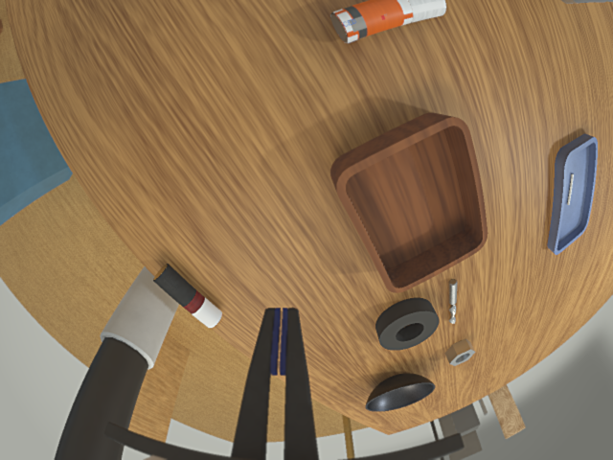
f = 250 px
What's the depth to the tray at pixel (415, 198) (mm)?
168 mm
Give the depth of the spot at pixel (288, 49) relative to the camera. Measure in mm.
119 mm
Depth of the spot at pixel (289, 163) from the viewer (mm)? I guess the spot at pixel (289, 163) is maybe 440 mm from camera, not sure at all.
156 mm
